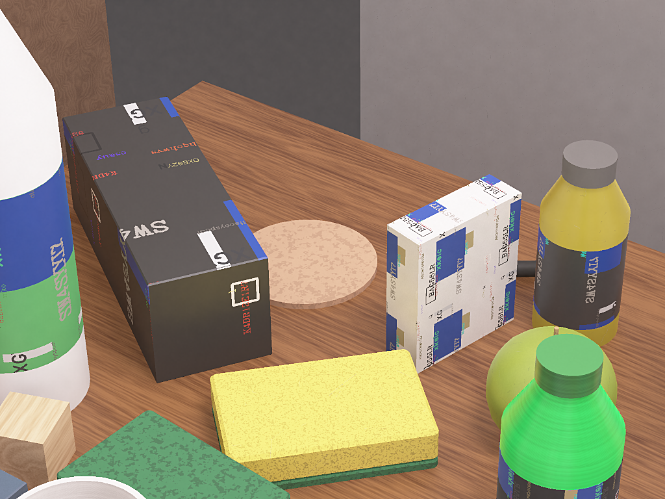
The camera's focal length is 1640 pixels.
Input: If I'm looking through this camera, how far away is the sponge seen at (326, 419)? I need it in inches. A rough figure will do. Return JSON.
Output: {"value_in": 34}
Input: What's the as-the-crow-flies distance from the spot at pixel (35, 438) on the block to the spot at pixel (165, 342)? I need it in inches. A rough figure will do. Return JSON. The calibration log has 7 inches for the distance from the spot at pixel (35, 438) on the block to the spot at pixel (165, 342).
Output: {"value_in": 7}
